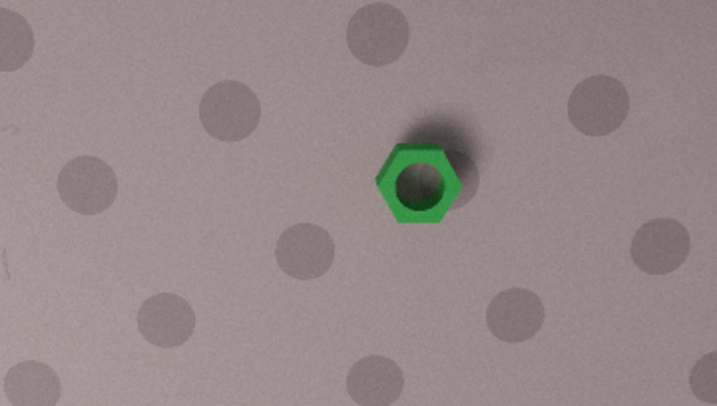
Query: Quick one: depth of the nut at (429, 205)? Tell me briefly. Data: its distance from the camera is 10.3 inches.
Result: That's given as 10.3 inches.
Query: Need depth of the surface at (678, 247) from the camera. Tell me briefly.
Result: The camera is 10.8 inches from the surface at (678, 247).
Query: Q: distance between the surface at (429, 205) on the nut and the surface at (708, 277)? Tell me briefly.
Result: I get 2.7 inches.
